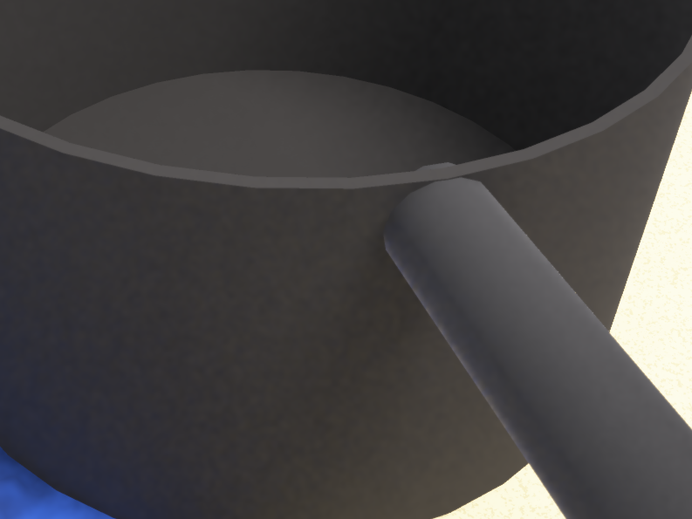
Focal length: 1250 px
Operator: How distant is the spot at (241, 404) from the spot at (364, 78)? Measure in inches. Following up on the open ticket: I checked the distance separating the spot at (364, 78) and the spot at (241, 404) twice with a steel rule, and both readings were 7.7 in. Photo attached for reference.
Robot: 7.7 in
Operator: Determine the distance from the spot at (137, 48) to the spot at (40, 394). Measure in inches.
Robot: 6.4 in
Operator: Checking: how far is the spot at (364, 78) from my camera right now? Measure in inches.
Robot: 16.9 in
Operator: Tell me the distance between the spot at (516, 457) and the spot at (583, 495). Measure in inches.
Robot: 5.7 in
